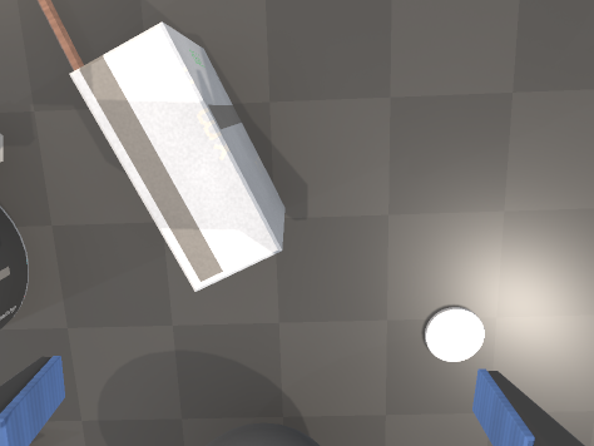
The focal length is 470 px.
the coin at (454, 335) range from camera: 18.2 cm
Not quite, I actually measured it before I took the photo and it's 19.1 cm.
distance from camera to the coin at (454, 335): 19.1 cm
